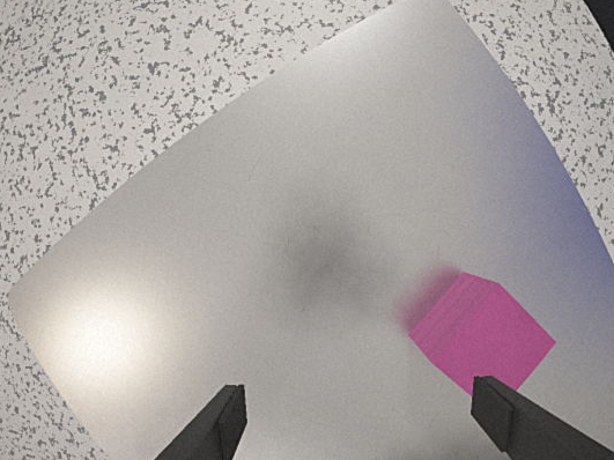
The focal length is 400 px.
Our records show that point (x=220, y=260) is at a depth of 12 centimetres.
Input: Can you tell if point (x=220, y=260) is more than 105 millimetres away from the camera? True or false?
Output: true
